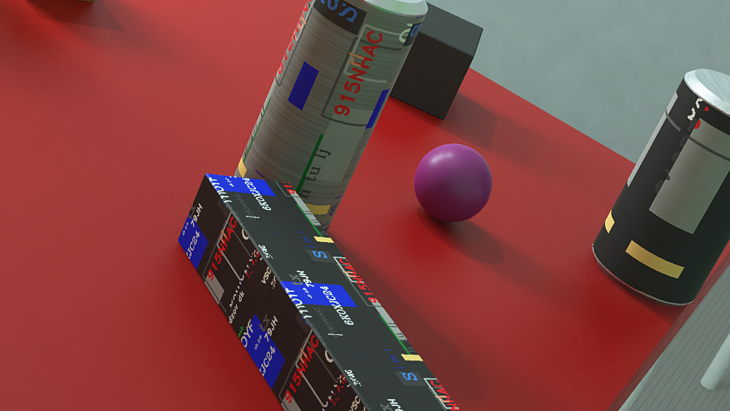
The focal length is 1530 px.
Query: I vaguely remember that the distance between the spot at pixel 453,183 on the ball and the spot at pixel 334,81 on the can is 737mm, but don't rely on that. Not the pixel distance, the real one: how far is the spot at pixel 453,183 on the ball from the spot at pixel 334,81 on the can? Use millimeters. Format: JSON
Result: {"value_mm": 136}
